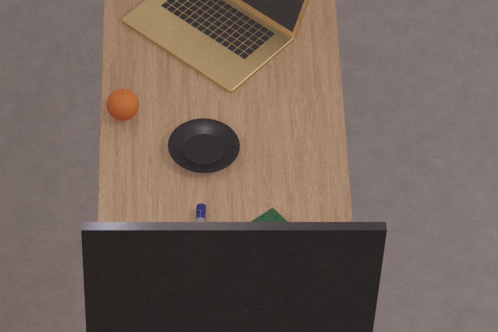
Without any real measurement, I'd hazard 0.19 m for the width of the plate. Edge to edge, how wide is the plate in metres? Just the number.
0.16
